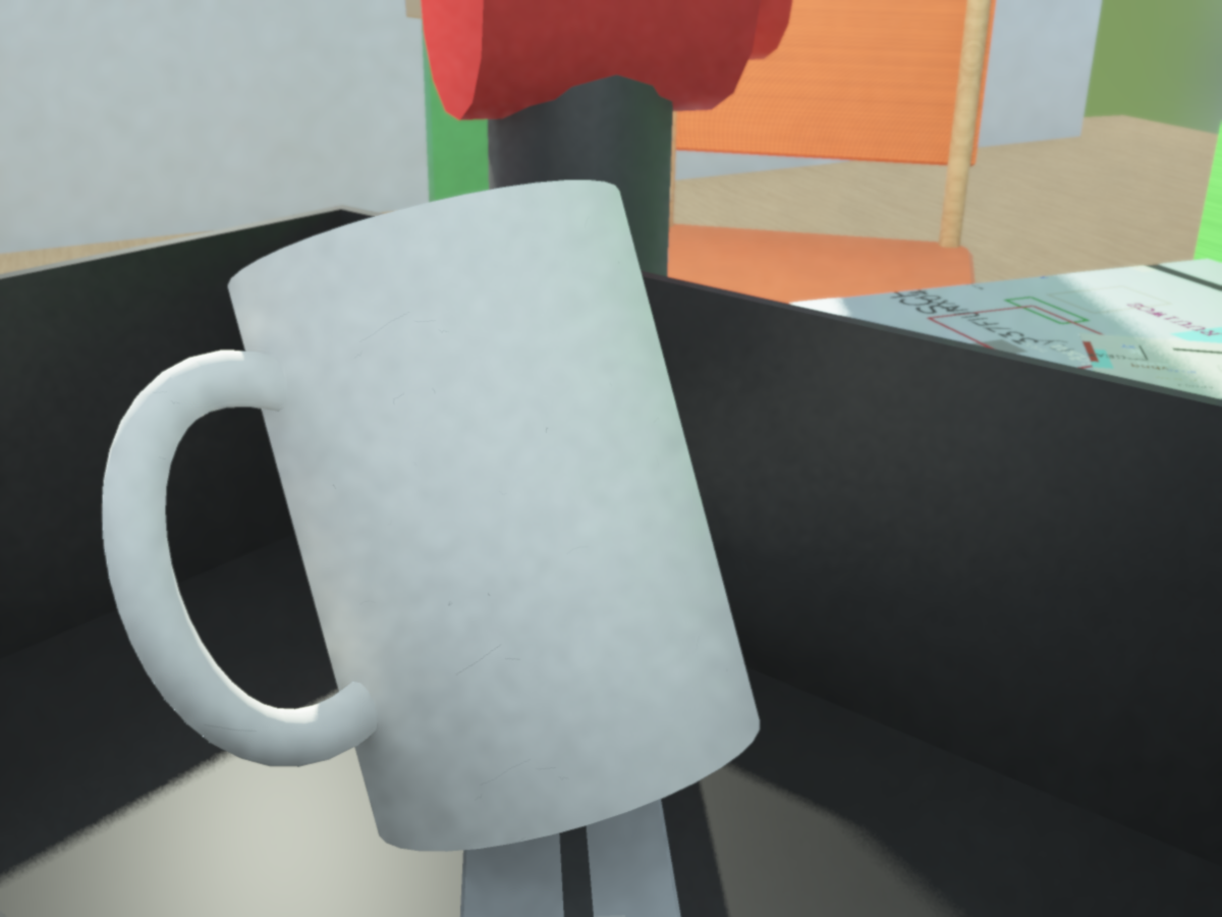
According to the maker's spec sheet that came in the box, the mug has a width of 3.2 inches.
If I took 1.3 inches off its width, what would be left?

That would be 1.9 inches.

